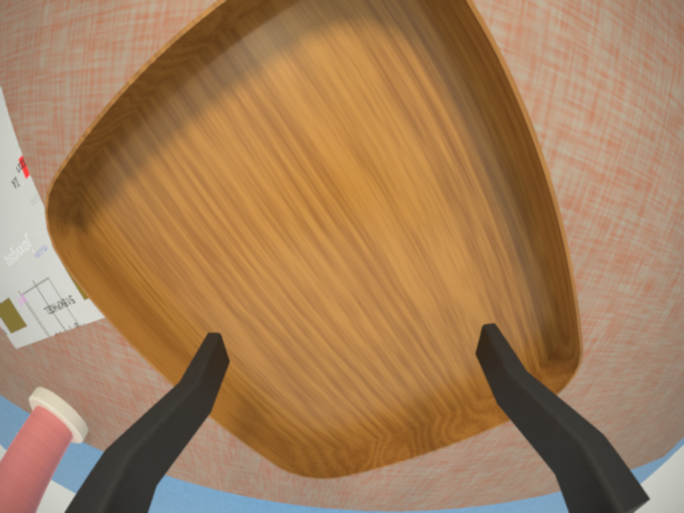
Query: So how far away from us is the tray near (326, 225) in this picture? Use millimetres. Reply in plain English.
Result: The tray near (326, 225) is at a depth of 167 mm.
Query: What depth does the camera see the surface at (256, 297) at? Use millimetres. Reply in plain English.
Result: The depth of the surface at (256, 297) is 188 mm.
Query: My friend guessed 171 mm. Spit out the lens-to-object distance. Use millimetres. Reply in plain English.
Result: Relative to the camera, the surface at (256, 297) sits at a depth of 188 mm.
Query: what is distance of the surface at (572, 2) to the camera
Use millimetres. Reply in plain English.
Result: The z-distance from the camera to the surface at (572, 2) is 108 mm.
